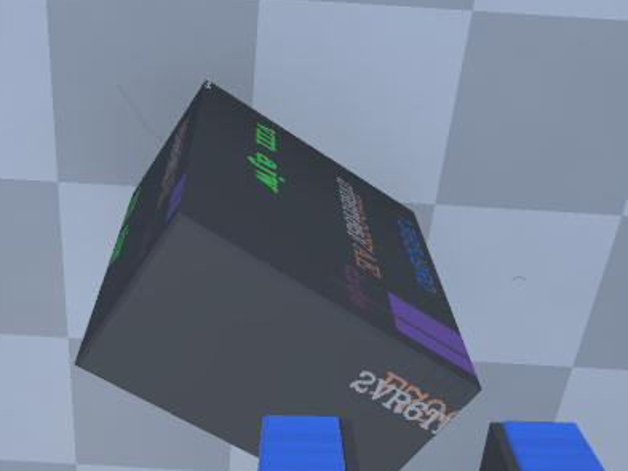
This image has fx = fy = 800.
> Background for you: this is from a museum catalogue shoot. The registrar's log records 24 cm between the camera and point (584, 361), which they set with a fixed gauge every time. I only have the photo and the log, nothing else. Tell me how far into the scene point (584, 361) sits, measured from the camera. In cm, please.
I'll go with the given 24 centimeters.
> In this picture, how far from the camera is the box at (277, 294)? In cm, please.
That's 13.4 centimeters.
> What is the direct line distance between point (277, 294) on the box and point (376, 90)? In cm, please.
It comes to 8.2 centimeters.
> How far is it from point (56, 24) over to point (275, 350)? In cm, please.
10 centimeters
